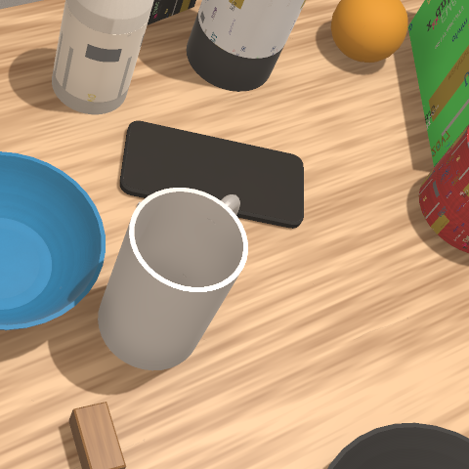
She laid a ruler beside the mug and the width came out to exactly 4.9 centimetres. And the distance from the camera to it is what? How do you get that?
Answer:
Actual span = 4.9 cm (your figure)
Edges: (117, 257), (225, 295)
Span in the image = sqrt((225 - 117)^2 + (295 - 257)^2) = 114 px
Focal length: about 880 px
Depth = focal length * actual span / span in the image = 880 * 4.9 / 114 = 37.8 cm
